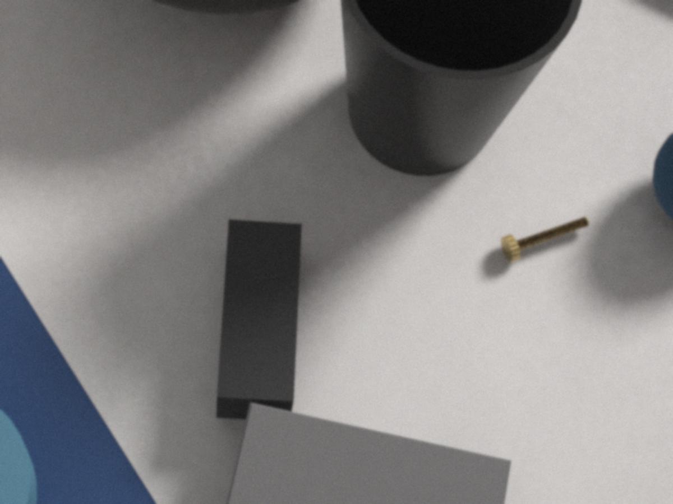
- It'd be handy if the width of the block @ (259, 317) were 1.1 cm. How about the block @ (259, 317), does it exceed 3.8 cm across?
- no
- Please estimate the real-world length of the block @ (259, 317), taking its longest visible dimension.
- around 6.4 cm
